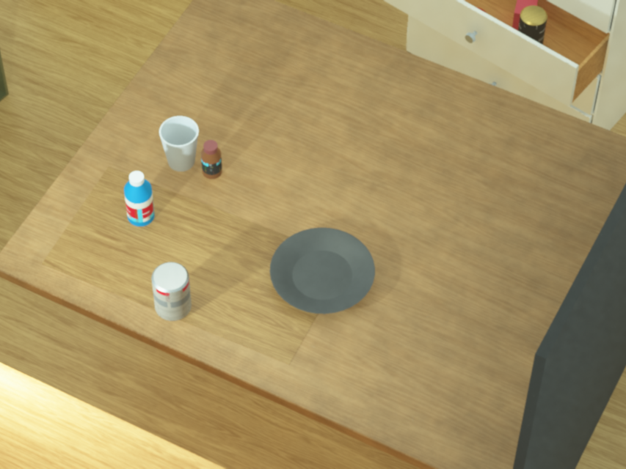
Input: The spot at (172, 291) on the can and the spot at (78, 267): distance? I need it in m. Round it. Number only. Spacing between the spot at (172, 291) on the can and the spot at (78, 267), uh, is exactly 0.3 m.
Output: 0.3
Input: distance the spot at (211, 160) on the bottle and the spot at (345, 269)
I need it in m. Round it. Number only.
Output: 0.4
